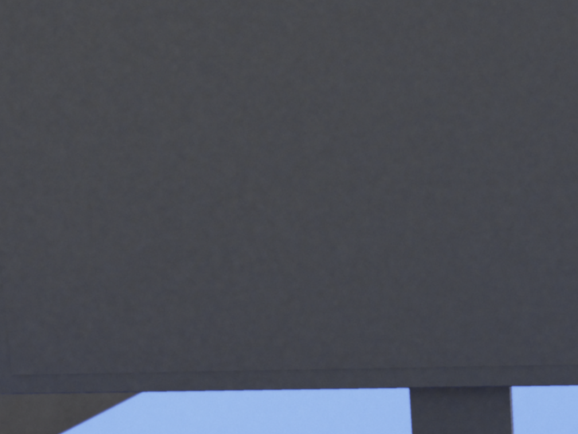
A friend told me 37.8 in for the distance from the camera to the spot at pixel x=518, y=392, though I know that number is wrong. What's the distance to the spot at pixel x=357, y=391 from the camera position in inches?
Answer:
45.6 in.
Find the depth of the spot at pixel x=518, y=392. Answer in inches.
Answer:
43.9 in.
